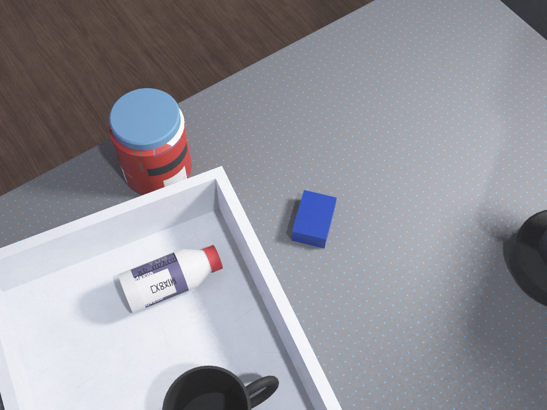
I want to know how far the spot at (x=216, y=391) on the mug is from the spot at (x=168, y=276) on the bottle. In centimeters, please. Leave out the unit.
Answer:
13.6
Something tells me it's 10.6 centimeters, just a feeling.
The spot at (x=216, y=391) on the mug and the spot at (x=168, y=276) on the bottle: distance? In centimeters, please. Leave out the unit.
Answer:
13.6
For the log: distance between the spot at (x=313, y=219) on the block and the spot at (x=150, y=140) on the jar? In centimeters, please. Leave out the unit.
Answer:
21.6
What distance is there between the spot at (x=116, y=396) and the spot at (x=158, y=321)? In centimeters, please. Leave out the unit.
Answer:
9.4
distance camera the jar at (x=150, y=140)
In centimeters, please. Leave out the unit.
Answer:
78.9
